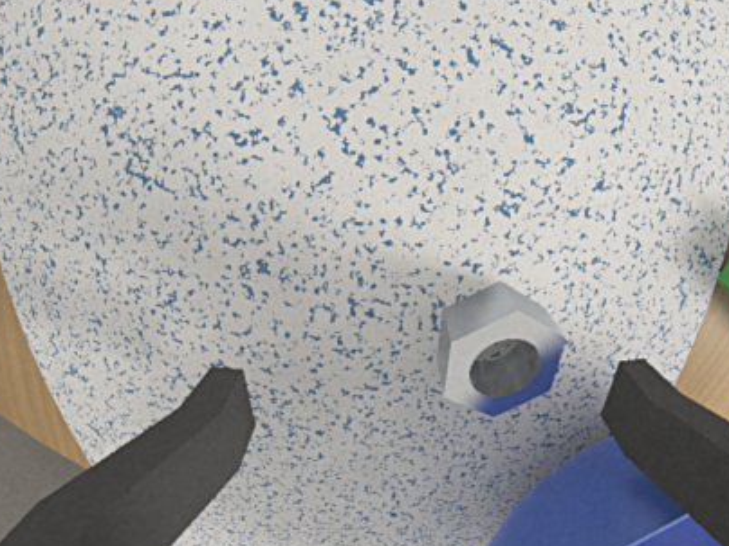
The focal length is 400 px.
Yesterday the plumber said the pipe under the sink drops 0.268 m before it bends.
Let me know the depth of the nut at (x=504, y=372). 0.113 m
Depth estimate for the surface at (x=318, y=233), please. 0.104 m
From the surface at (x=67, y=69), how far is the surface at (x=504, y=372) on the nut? 0.159 m
